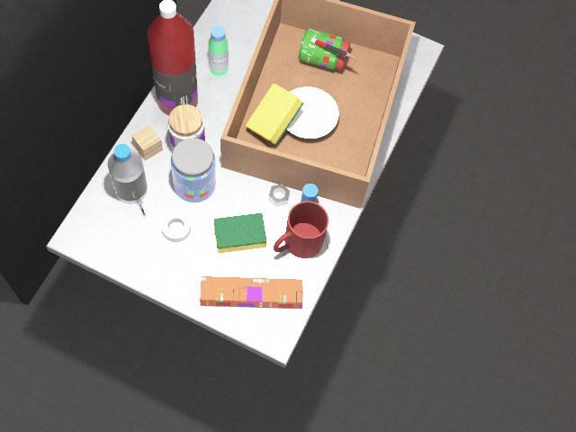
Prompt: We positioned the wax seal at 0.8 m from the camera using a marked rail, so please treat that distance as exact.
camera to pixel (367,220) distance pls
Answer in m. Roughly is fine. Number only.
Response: 2.4

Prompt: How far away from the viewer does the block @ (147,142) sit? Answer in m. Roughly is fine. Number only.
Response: 1.7

